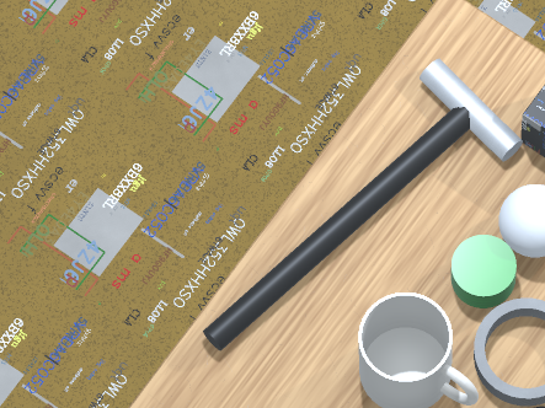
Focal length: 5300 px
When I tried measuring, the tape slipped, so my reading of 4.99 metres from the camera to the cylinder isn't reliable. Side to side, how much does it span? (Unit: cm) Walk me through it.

Depth ≈ 480.1 cm
Edge pixels: (452, 271), (516, 271)
Size in pixels = 516 − 452 = 64 px
Physical size = depth × size in pixels ÷ focal length = 480.1 × 64 ÷ 5300 = 5.8 cm
